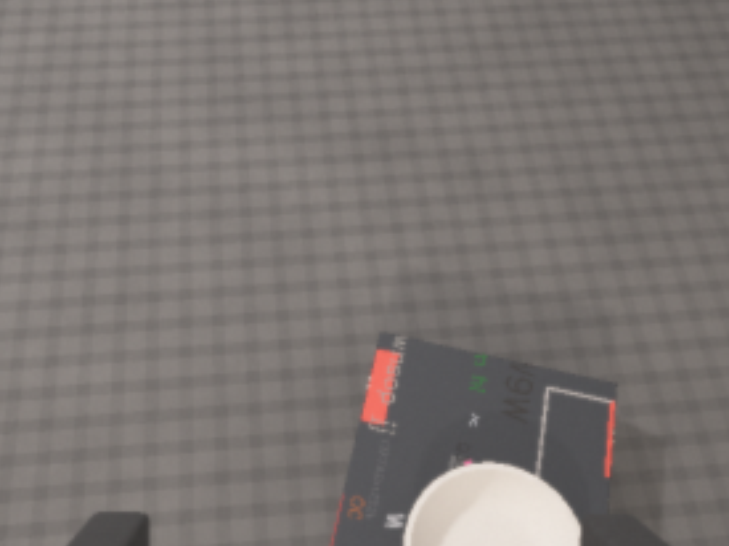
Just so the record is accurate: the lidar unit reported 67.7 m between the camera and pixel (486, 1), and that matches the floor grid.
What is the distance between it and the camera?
About 67.7 centimeters, going by the photo. Is 67.7 m a typo?

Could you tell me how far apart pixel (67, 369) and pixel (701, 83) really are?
49.5 centimeters

